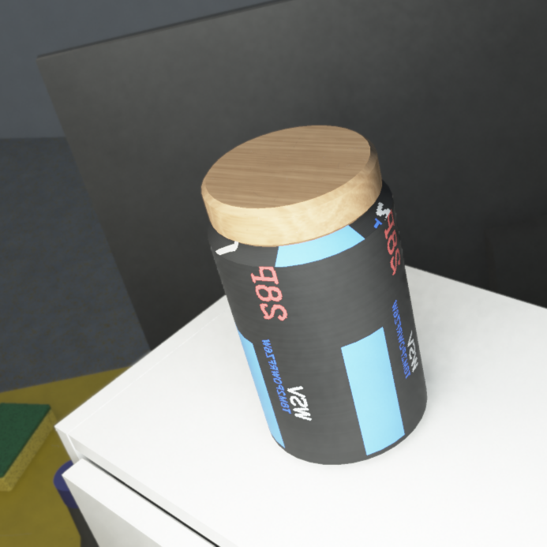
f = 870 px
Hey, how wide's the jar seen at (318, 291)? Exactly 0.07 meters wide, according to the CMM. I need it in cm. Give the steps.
Physical size ≈ 7.0 cm (your figure)
So the width is 7.0 cm.
